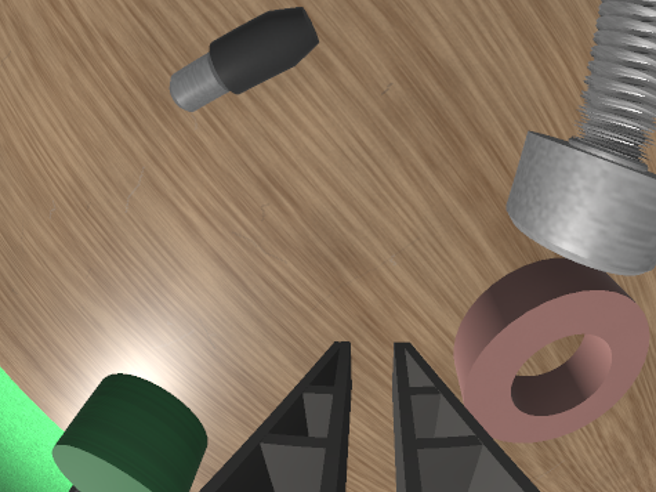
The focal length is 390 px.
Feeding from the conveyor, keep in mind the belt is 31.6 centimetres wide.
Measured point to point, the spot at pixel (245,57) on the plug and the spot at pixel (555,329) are 9.7 centimetres apart.
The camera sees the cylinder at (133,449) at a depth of 11.1 centimetres.
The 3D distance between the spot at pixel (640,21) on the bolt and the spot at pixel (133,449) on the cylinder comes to 17.9 centimetres.
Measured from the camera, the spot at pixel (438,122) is 8.8 centimetres away.
